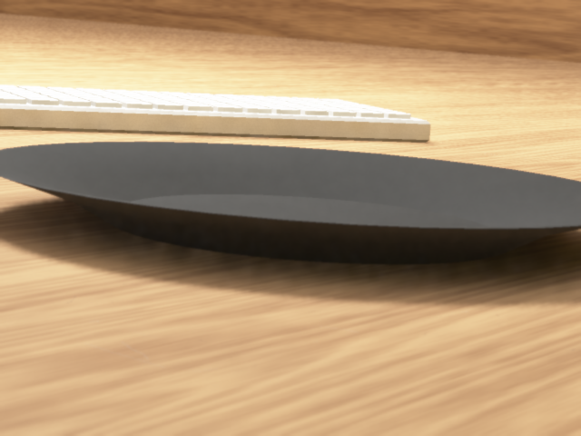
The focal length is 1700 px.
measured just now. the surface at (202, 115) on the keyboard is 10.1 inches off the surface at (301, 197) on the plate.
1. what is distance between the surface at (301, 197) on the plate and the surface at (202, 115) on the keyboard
I get 10.1 inches.
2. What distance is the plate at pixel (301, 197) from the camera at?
It's 22.7 inches away.
